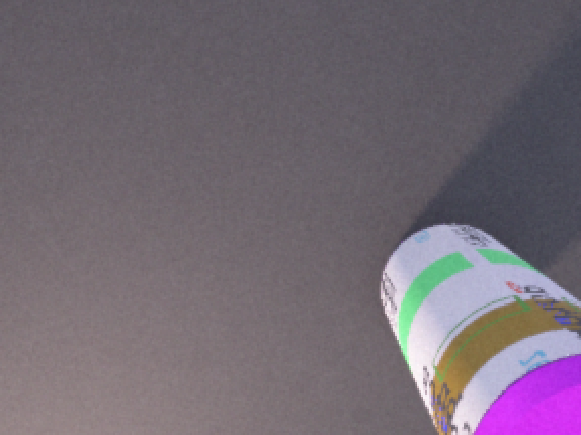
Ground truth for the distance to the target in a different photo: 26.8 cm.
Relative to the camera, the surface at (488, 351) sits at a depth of 15 cm.
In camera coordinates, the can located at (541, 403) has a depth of 13 cm.
